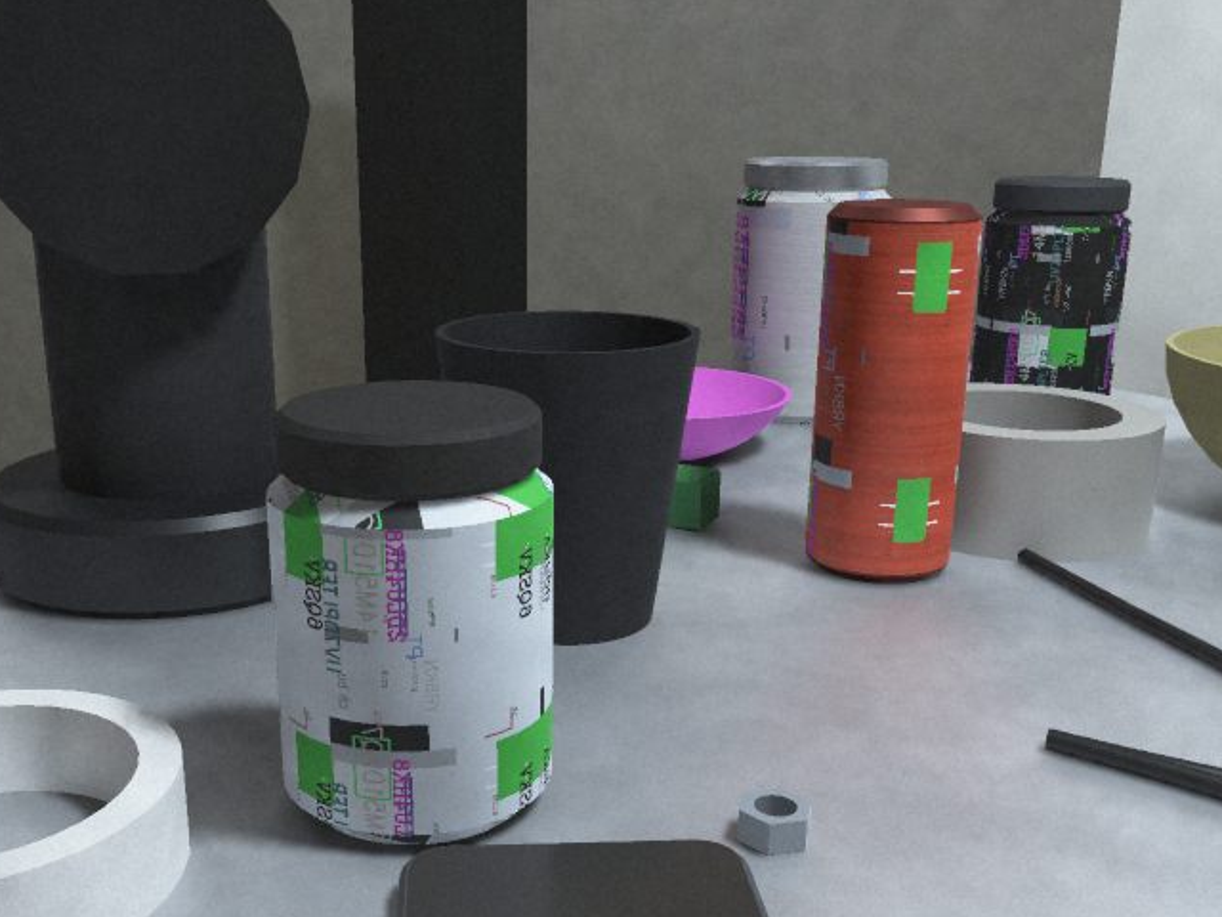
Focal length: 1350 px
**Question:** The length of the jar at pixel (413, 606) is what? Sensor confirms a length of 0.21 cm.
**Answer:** That 0.21 cm doesn't fit this picture. I'd estimate 11.1 cm.

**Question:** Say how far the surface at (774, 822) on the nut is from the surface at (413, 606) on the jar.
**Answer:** 9.9 cm

